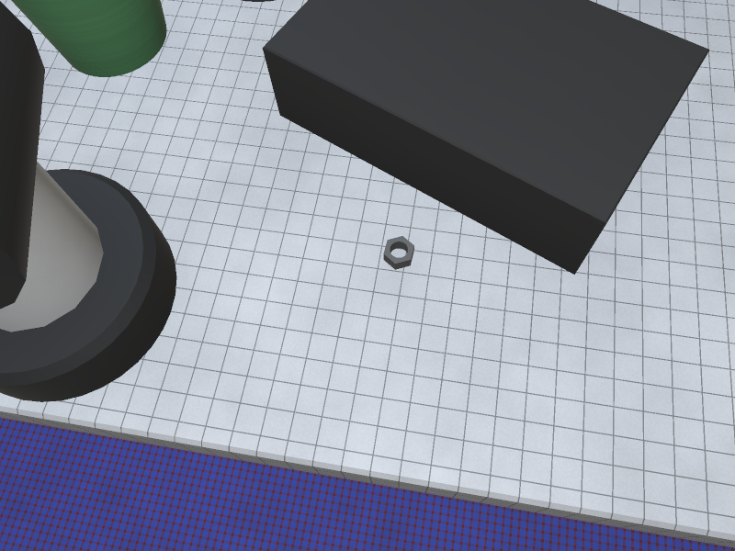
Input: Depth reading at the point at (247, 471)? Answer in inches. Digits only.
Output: 44.5
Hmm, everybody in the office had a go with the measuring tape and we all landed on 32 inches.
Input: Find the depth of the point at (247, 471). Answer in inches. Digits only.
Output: 32
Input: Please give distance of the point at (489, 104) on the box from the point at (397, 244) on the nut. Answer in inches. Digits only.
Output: 2.1
